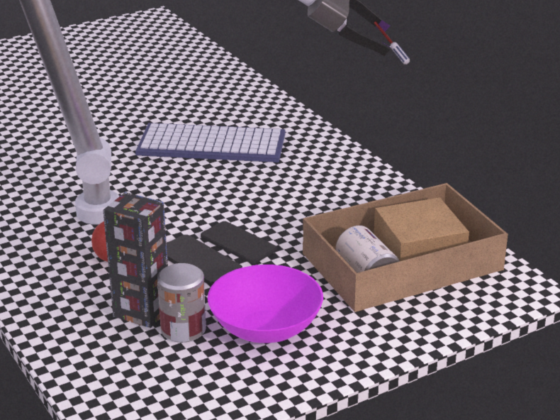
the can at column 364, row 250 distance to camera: 6 feet.
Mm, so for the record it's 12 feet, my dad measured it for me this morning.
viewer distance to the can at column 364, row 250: 12 feet.
